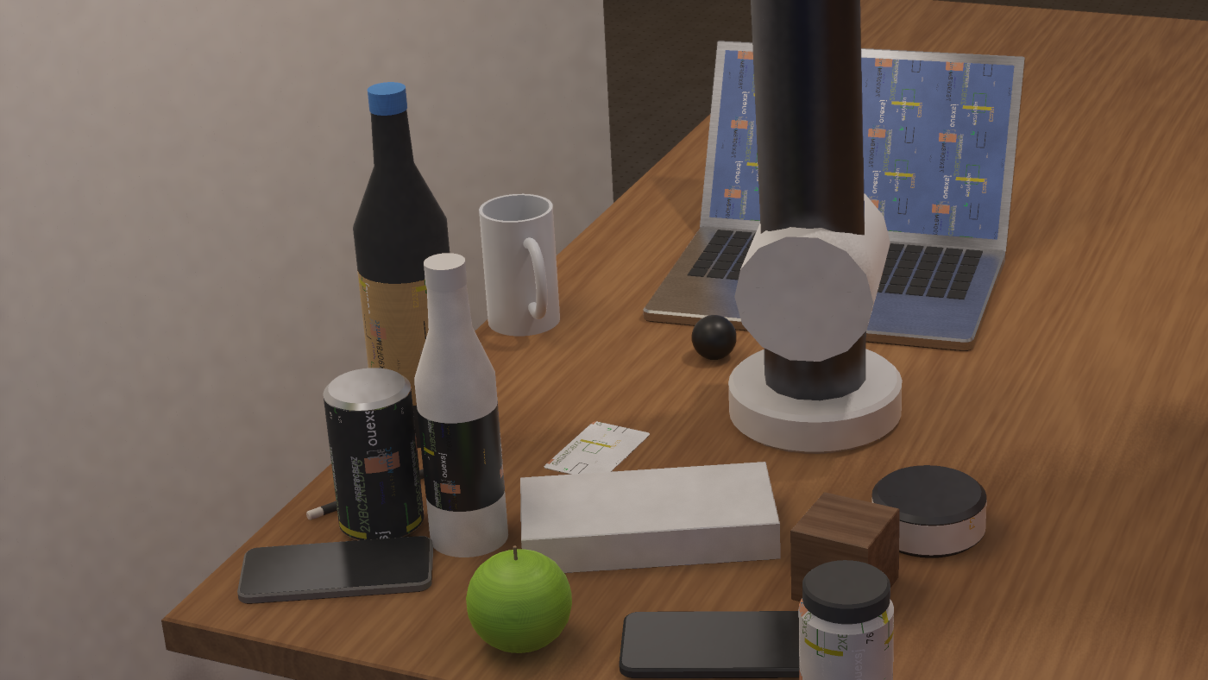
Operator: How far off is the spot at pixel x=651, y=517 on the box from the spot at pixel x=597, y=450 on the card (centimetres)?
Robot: 17
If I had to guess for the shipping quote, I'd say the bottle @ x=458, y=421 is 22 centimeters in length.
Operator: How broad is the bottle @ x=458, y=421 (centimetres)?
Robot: 6
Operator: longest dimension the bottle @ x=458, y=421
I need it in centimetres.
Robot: 24
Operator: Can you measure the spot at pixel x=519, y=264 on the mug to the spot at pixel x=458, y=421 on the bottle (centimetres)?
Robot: 38
